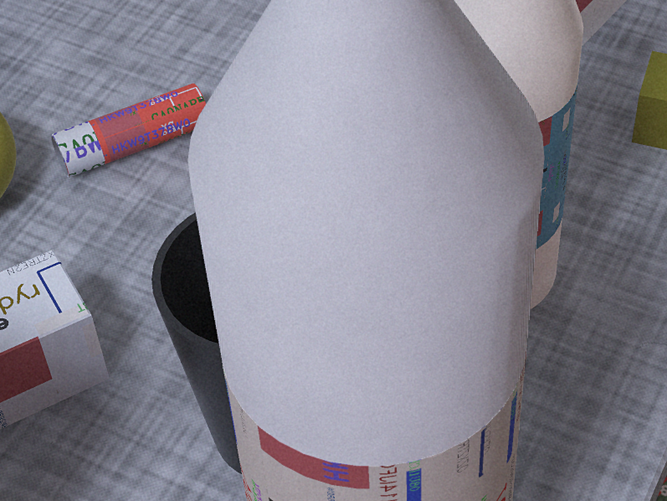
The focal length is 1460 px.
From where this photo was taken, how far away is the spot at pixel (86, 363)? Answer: 23.3 inches.
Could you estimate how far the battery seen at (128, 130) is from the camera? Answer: The camera is 26.5 inches from the battery seen at (128, 130).
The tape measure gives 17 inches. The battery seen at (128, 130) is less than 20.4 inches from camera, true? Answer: yes
